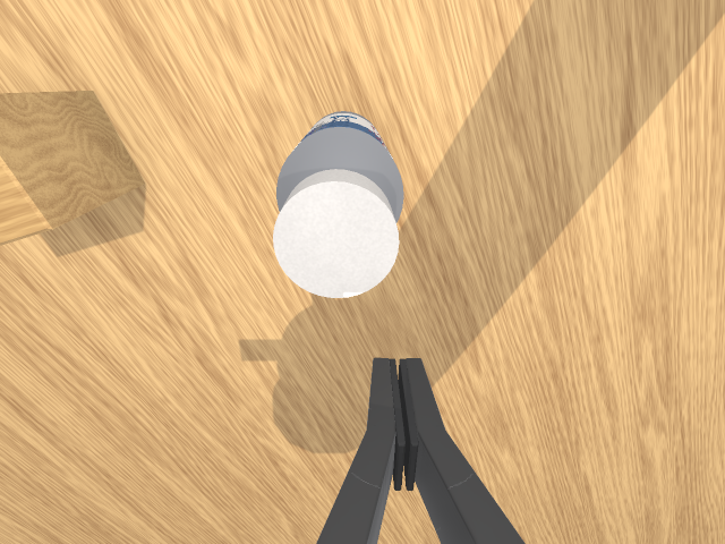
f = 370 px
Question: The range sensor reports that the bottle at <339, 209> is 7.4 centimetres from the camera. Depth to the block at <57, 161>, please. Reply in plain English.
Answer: That's 13.3 centimetres.

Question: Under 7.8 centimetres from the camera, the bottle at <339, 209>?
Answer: yes

